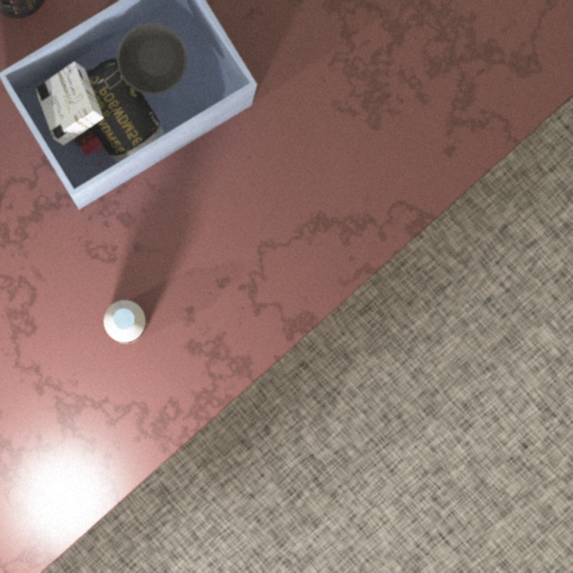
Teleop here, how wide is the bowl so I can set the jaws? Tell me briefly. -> 10 centimetres or so.
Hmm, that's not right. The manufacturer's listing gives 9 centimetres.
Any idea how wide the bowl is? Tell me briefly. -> 9 centimetres wide.
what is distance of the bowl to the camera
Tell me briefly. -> 298 centimetres.
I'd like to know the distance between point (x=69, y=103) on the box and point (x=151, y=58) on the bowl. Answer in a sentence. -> I get 13 centimetres.
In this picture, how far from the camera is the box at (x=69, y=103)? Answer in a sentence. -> That's 293 centimetres.
